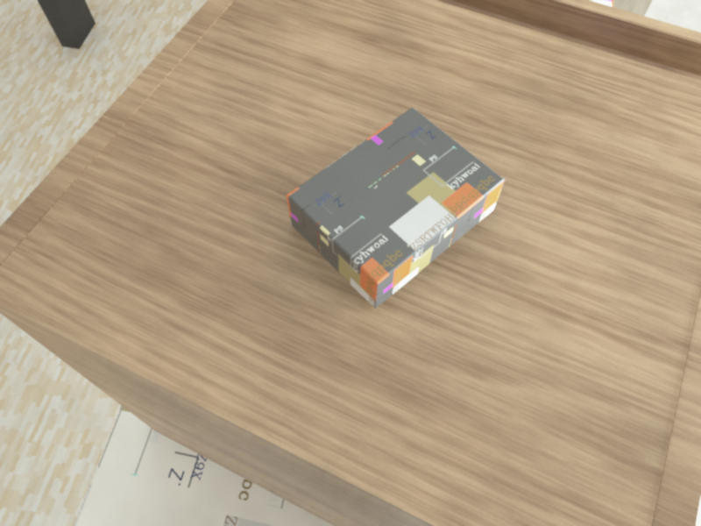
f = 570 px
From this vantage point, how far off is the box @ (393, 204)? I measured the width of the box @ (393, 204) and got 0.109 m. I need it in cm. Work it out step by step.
True size = 10.9 cm (from the question)
Edge pixels: (324, 257), (459, 144)
Size in pixels = sqrt((459 - 324)**2 + (257 - 144)**2) = 176 px
Depth = focal length * true size / size in pixels = 570 * 10.9 / 176 = 35.3 cm
